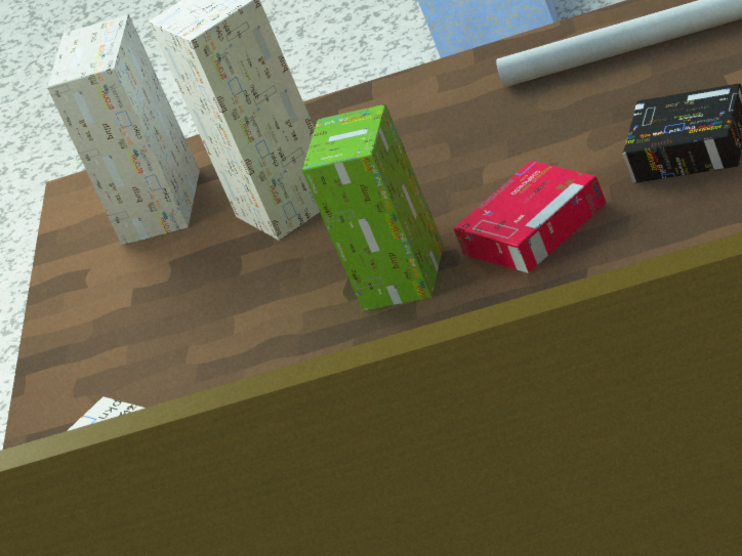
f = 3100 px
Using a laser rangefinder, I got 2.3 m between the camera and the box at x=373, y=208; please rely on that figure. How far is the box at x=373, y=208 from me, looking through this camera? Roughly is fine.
2.3 m from the camera.
